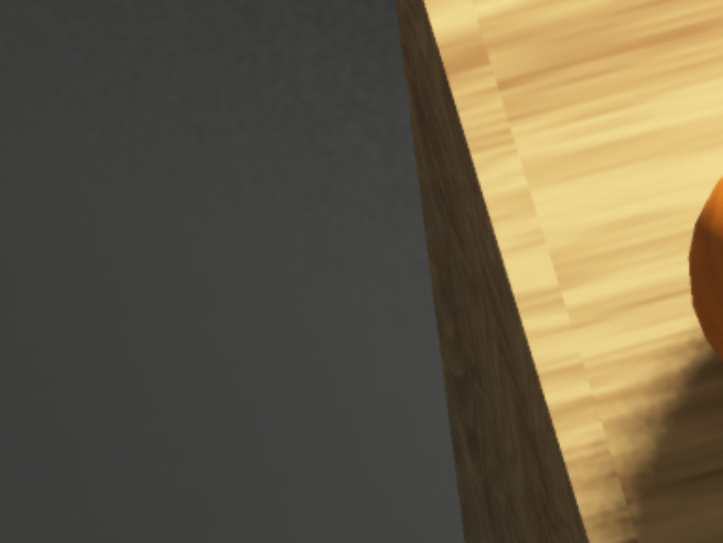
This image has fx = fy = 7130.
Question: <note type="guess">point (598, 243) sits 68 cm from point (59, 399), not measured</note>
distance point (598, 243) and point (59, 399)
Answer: Somewhere around 65 cm.

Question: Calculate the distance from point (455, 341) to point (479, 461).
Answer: Roughly 5 cm.

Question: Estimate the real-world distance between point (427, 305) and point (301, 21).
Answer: It comes to 11 cm.

